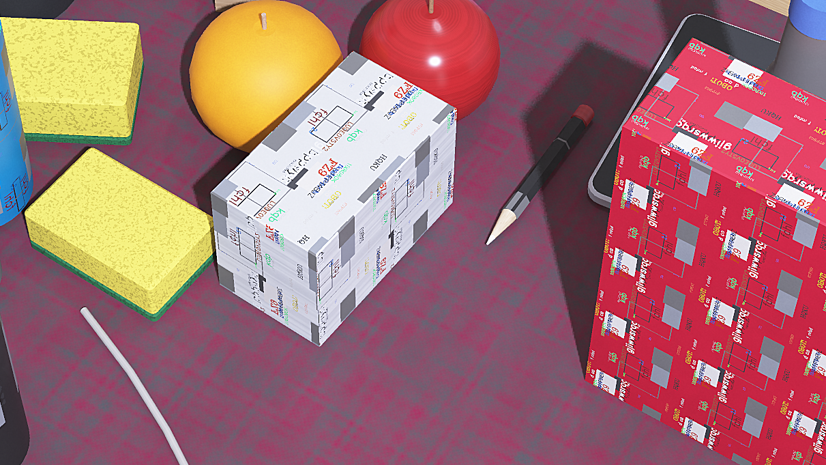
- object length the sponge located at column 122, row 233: 0.091 m
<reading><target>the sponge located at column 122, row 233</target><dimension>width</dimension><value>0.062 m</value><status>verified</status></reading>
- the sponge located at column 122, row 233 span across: 0.062 m
